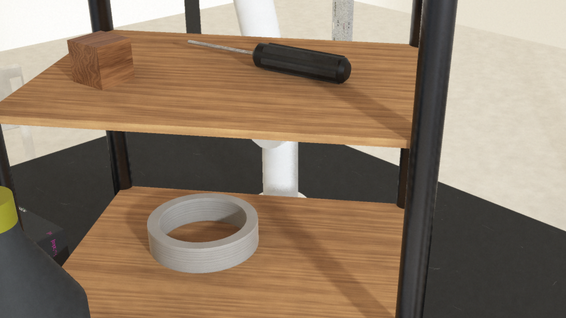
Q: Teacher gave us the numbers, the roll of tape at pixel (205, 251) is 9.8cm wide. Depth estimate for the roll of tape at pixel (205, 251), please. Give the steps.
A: Actual span ≈ 9.8 cm (given)
Edge pixels: (149, 237), (258, 228)
Span in the image = √((258 - 149)² + (237 - 228)²) = 109 px
Focal length ≈ 700 px
Depth = focal length × actual span / span in the image = 700 × 9.8 / 109 = 62.9 cm
